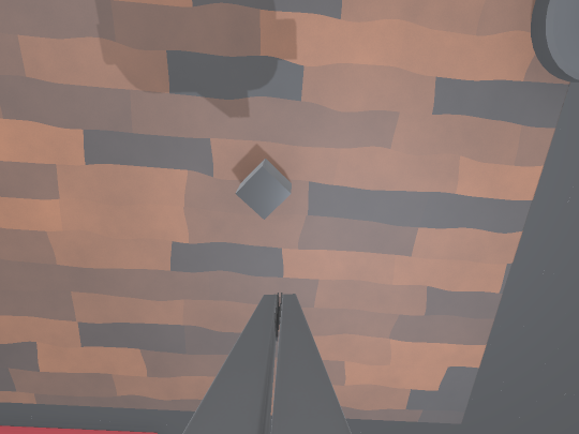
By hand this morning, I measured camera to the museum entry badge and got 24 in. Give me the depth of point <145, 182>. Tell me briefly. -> The depth is 12 in.
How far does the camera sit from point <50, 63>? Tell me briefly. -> It's 10.9 in away.
